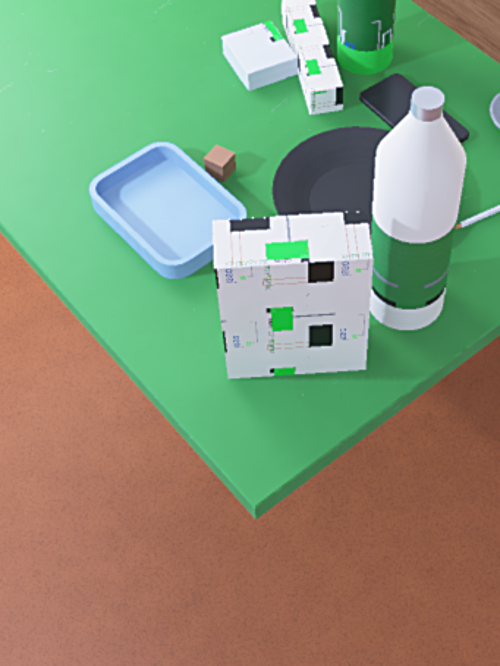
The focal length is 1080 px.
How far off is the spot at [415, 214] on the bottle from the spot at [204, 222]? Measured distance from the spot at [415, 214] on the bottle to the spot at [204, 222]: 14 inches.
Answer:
You said it's 14 inches.
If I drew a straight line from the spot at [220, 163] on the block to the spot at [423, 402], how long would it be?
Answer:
Straight line: 34 inches.
